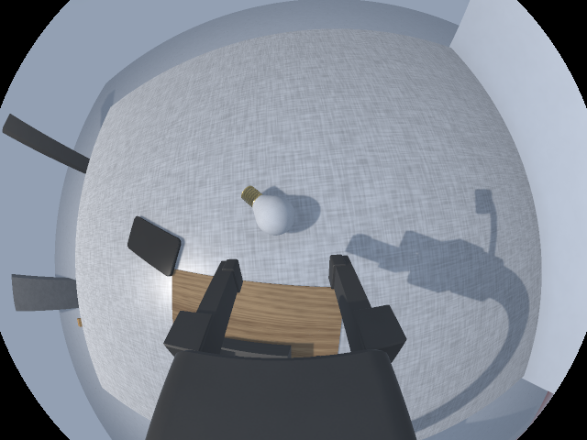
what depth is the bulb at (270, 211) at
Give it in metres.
About 0.252 metres from the camera.

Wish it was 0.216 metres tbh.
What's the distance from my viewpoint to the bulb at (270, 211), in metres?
It's 0.252 metres away.

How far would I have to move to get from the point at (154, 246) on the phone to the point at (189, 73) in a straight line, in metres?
It comes to 0.525 metres.

